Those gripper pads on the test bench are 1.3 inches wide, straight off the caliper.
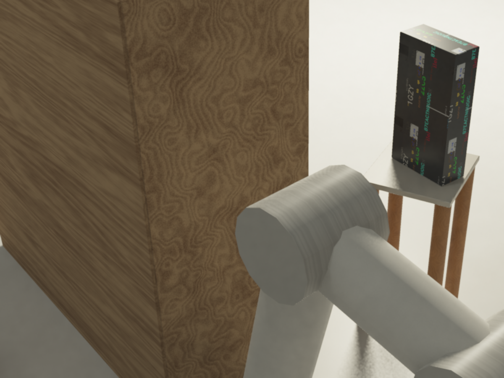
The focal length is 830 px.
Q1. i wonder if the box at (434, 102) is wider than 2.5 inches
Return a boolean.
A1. true

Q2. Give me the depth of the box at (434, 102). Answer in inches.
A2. 38.7 inches

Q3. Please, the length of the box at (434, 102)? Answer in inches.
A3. 7.1 inches

